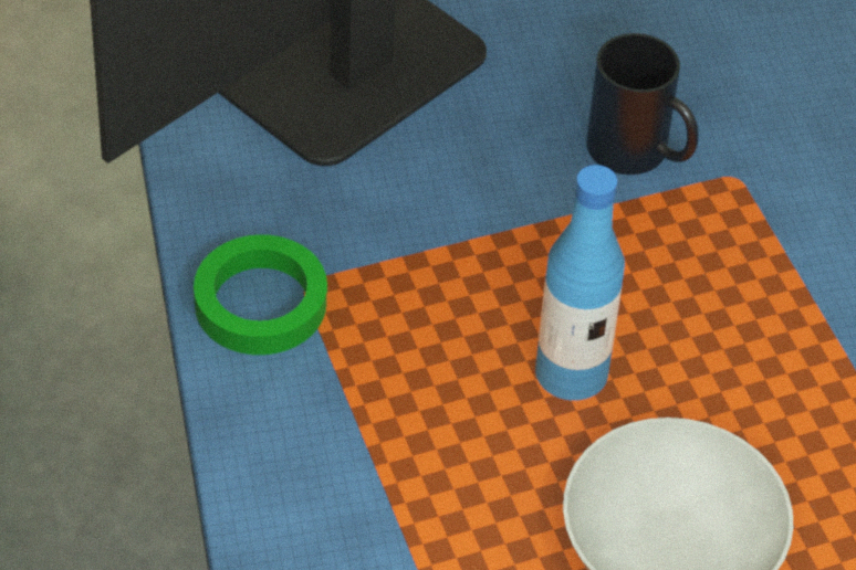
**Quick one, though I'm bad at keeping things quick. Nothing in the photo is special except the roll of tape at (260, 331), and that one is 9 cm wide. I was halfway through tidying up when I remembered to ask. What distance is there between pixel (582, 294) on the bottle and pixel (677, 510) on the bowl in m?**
About 0.16 metres.

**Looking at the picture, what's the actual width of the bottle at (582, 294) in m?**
About 0.05 metres.

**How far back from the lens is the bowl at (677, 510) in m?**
About 1.58 metres.

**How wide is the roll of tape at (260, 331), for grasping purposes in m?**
0.09 metres.

